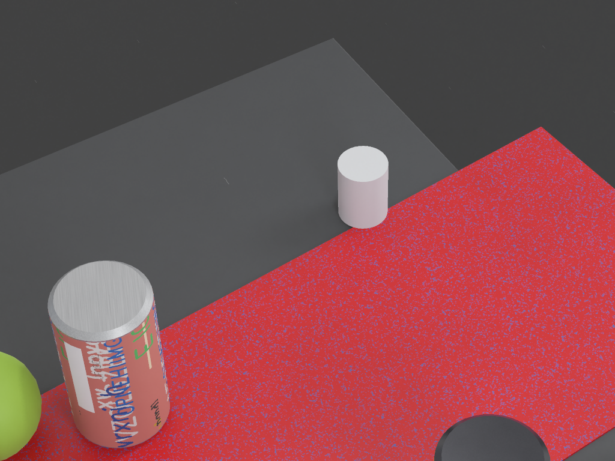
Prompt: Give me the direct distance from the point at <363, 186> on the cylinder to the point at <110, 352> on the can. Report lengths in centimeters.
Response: About 26 cm, straight-line.

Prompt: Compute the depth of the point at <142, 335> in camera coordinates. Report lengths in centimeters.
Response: The depth is 96 cm.

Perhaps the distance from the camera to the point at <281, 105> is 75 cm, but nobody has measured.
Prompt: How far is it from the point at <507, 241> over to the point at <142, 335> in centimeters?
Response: Just about 32 cm.

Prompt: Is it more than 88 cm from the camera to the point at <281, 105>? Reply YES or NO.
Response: YES.

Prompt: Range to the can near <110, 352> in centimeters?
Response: It's about 95 cm away.

